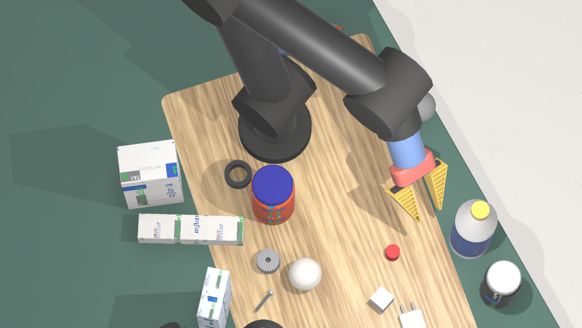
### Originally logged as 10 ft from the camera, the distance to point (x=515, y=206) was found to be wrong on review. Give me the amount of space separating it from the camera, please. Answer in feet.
13.1 ft

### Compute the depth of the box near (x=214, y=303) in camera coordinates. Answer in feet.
10 ft

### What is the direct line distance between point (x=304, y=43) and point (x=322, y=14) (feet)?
1.8 ft

